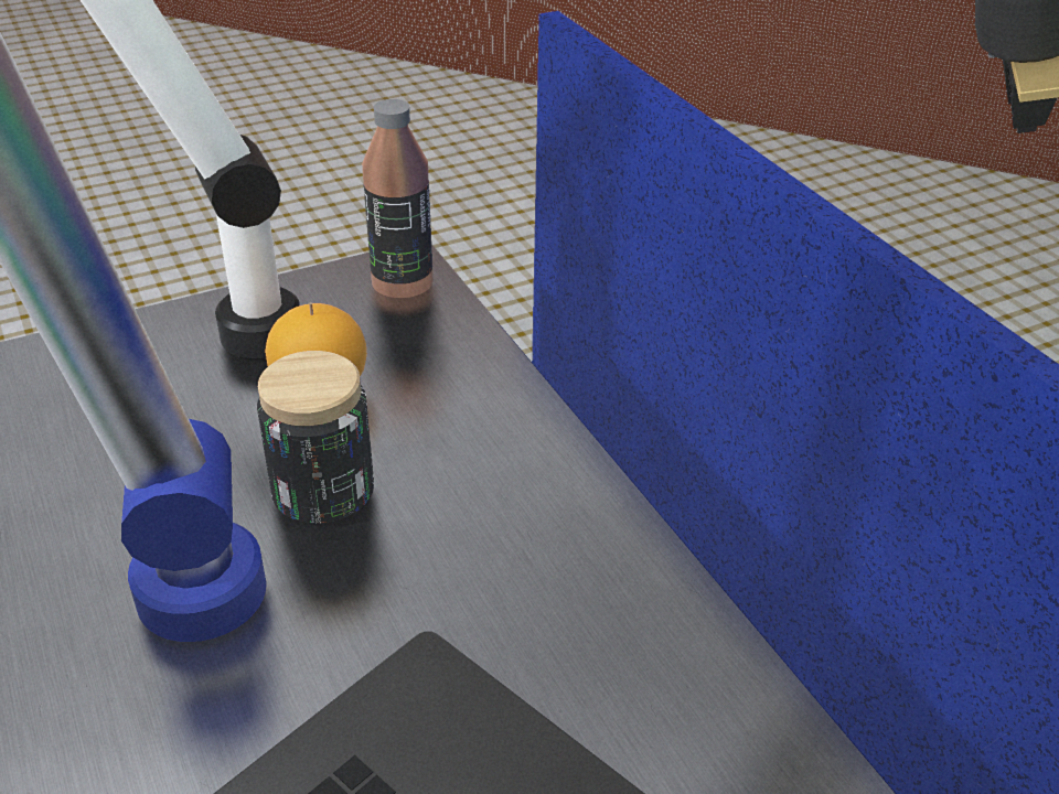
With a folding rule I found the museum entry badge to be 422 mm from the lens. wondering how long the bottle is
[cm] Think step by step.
Depth ≈ 102.2 cm
Edges: (389, 99), (405, 297)
Size in pixels = √((405 − 389)² + (297 − 99)²) = 199 px
Focal length ≈ 1170 px
Actual size = depth × size in pixels / focal length = 102.2 × 199 / 1170 = 17.4 cm
